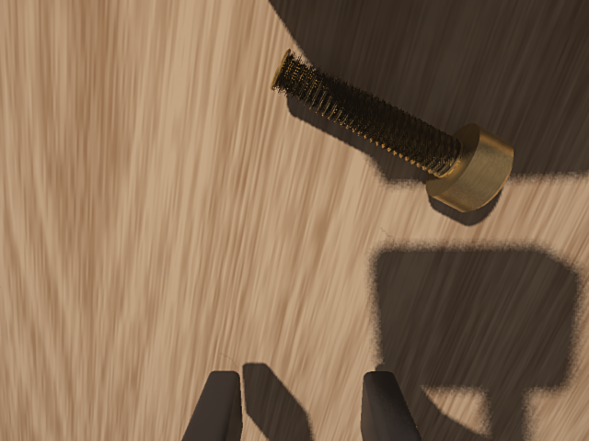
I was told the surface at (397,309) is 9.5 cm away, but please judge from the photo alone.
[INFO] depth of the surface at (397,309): 11.5 cm.
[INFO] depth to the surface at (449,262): 10.9 cm.
